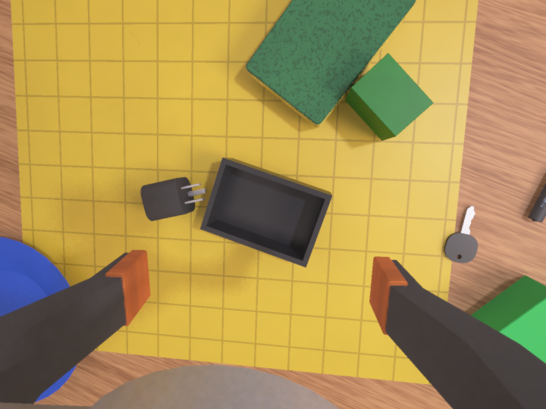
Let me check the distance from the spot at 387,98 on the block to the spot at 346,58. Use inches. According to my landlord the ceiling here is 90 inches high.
About 1.9 inches.
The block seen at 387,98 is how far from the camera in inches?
About 9.7 inches.
